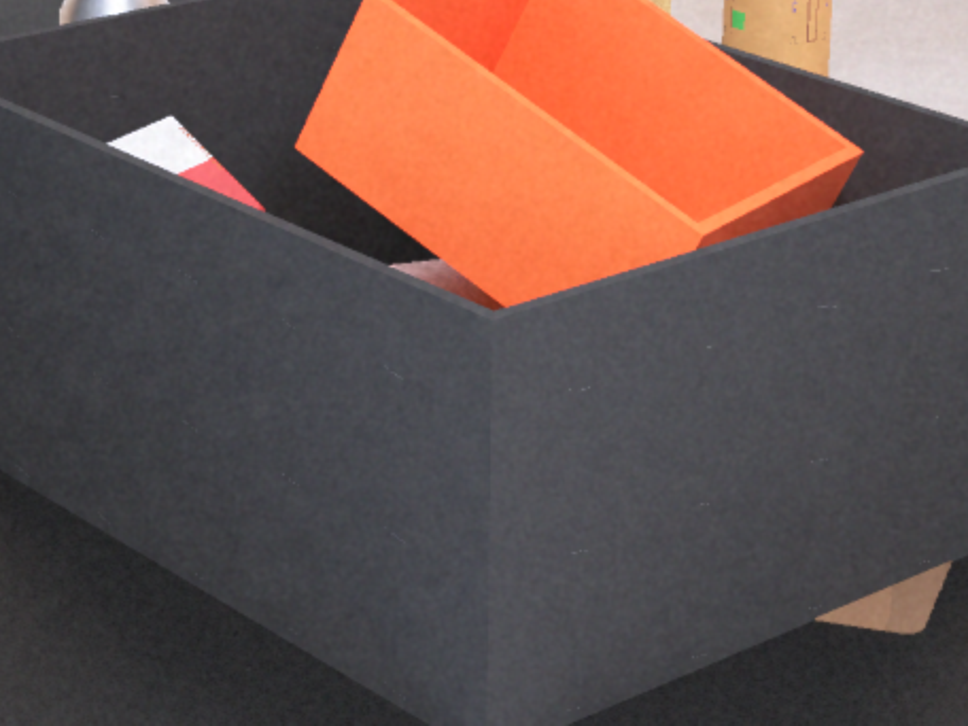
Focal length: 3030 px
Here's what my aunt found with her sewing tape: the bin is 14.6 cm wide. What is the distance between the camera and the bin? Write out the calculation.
Physical span ≈ 14.6 cm (given)
Opposite edges: (363, 2), (708, 246)
Span in the image = sqrt((708 - 363)^2 + (246 - 2)^2) = 423 px
Distance = focal length * physical span / span in the image = 3030 * 14.6 / 423 = 104.6 cm
